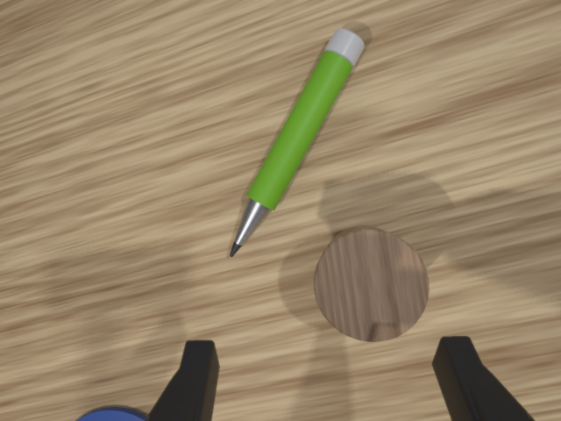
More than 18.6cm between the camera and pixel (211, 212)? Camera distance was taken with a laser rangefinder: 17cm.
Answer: no
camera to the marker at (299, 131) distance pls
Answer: approximately 14.9cm
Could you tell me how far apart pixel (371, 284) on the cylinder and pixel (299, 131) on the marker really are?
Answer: approximately 6.7cm
